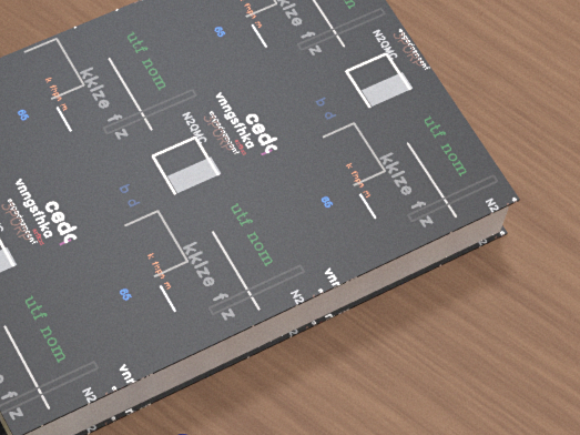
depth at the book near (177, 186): 66.7 centimeters.
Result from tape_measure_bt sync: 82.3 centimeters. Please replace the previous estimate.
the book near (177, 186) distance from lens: 82.3 centimeters.
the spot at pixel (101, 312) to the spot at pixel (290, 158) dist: 9.9 centimeters.
